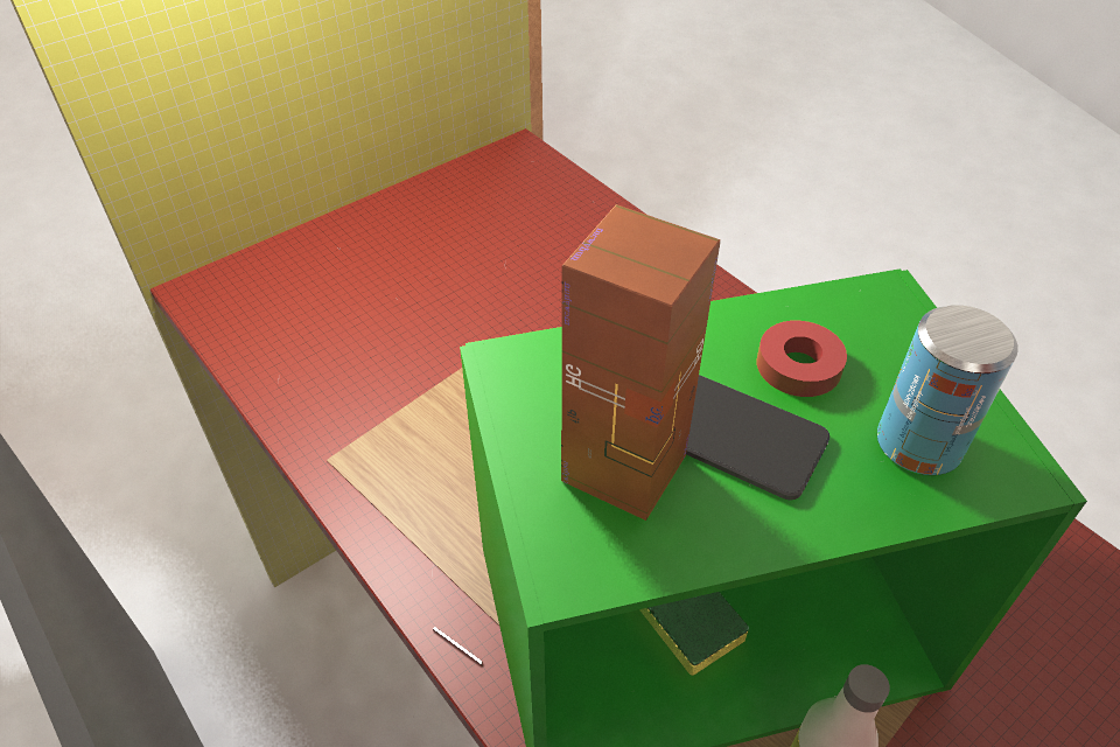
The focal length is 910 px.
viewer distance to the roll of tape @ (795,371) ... 0.745 m
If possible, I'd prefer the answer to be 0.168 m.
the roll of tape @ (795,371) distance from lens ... 0.745 m
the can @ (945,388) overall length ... 0.129 m
